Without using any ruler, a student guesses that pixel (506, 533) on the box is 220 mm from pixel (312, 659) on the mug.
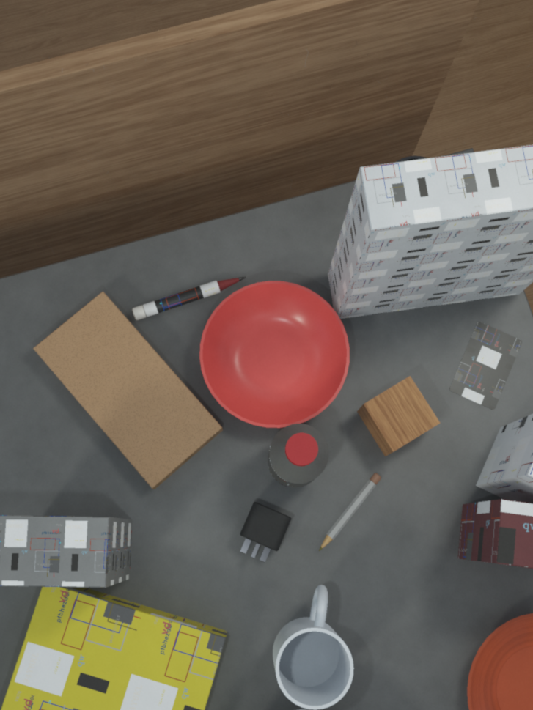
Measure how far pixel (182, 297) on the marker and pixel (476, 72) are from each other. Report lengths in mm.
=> Around 1016 mm, point to point.
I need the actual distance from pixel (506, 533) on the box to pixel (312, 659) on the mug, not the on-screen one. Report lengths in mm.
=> Looks like 257 mm.
